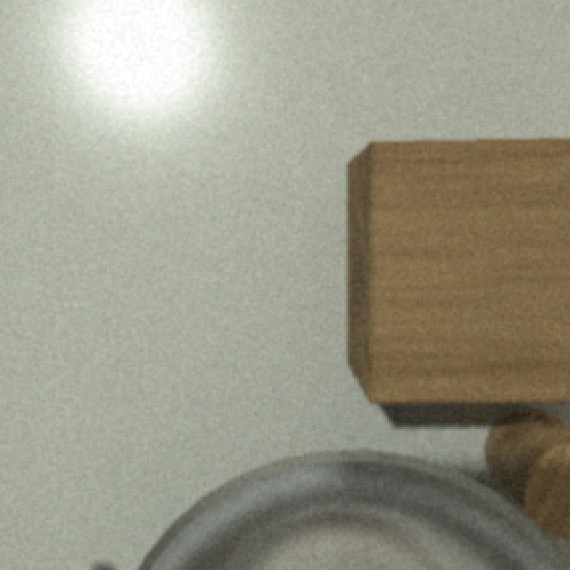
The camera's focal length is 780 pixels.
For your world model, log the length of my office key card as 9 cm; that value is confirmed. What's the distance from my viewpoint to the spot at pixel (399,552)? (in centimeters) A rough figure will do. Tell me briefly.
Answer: About 23 cm.
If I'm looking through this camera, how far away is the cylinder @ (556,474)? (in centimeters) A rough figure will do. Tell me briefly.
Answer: I'd estimate 19 cm.
